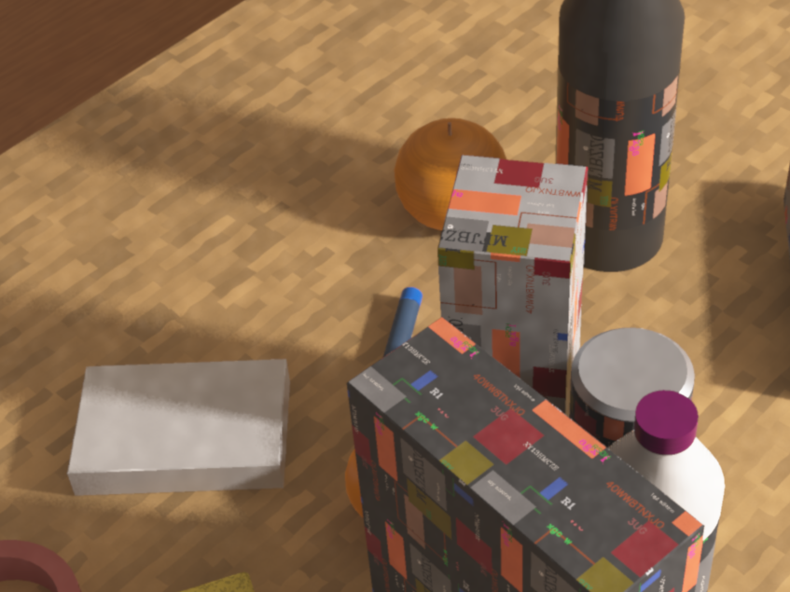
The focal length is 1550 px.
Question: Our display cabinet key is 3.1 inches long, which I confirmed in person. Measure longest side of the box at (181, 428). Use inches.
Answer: 5.1 inches

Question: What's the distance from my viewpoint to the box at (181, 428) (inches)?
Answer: 37.1 inches

